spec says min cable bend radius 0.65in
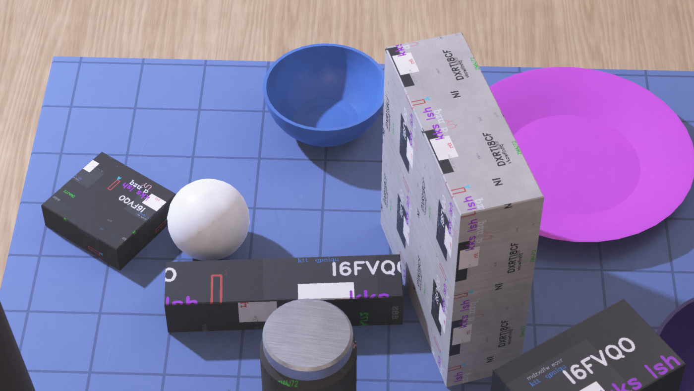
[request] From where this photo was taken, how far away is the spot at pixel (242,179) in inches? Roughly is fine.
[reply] approx. 53in
